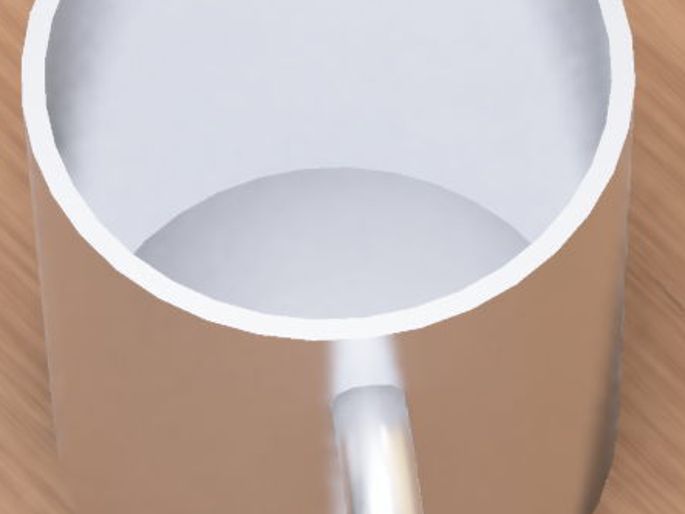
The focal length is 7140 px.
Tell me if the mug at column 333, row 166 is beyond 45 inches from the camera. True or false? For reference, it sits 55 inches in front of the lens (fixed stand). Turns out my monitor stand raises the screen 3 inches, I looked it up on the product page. True.
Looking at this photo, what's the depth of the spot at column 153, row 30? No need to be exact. That's 52 inches.
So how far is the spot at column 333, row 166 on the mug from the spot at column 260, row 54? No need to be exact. It comes to 2 inches.
